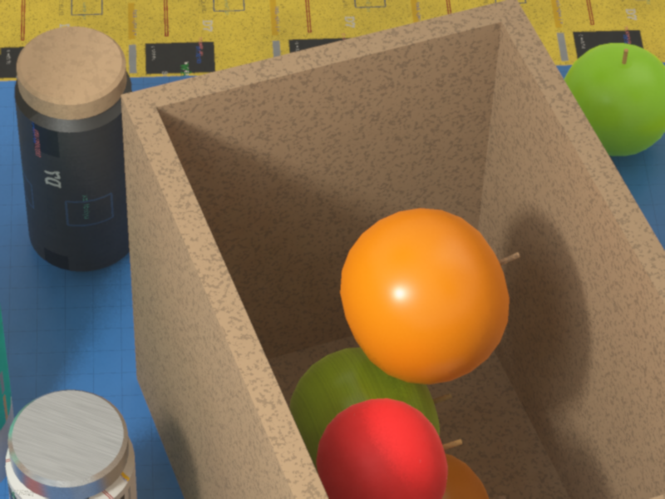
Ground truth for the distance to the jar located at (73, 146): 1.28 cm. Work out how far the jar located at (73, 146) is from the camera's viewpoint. About 1.28m, going by the photo. Is 1.28 cm a typo?
